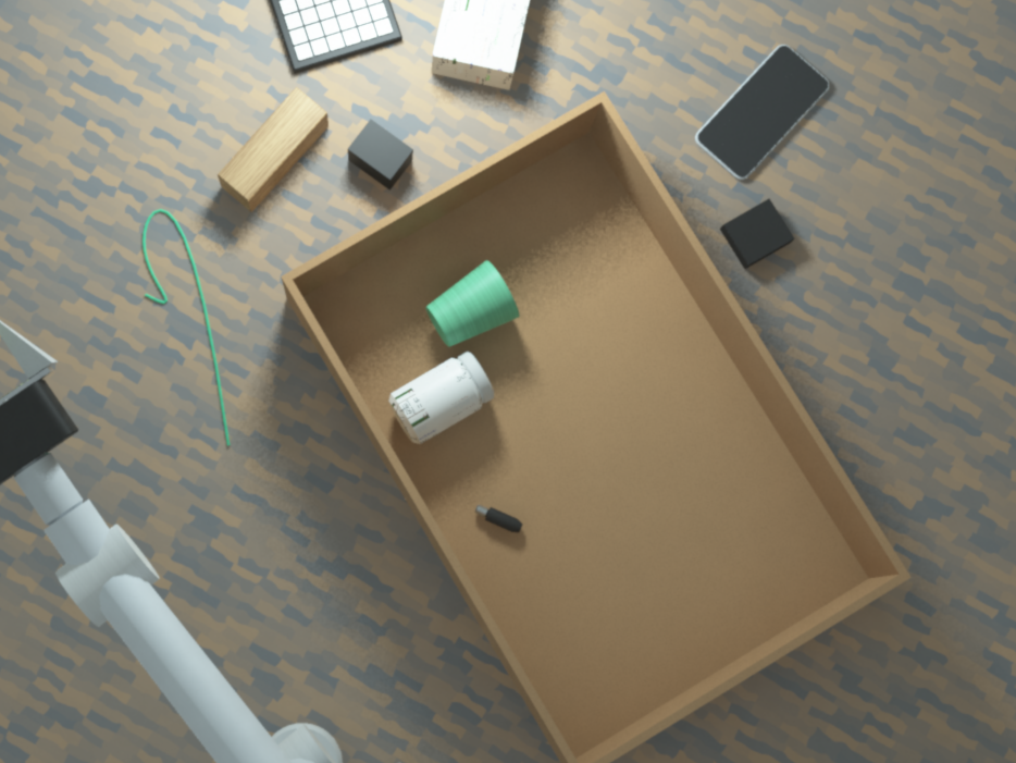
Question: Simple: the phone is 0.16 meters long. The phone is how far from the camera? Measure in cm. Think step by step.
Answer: Physical size ≈ 16.0 cm (your figure)
Endpoints: (715, 162), (807, 63)
Size in the image = √((807 − 715)² + (162 − 63)²) = 135 px
Focal length ≈ 1820 px
Depth = focal length × physical size ÷ size in the image = 1820 × 16.0 ÷ 135 = 215.7 cm
